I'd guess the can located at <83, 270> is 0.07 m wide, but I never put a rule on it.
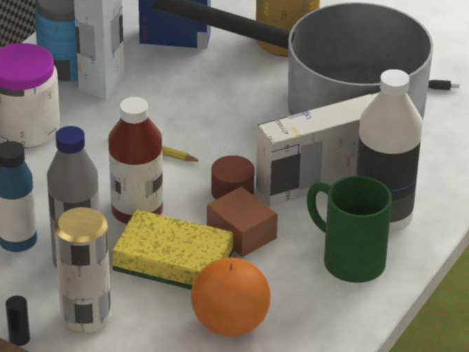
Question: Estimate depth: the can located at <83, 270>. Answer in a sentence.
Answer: The camera depth at the can located at <83, 270> is 1.72 m.

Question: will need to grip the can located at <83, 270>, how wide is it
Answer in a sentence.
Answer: Width-wise, the can located at <83, 270> comes in at 0.05 m.

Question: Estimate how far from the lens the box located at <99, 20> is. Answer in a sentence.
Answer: The distance from the camera to the box located at <99, 20> is 2.03 m.

